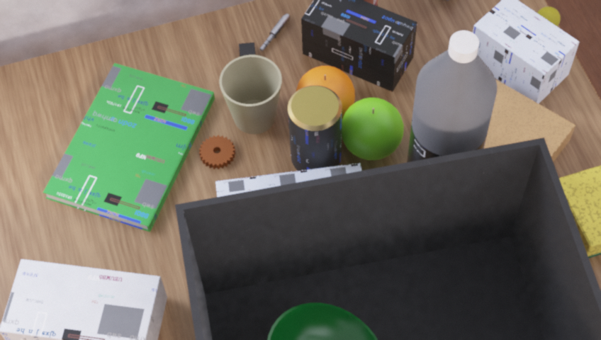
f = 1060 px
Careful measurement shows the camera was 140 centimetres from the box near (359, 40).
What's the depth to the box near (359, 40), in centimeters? 140
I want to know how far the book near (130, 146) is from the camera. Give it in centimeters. 140.1
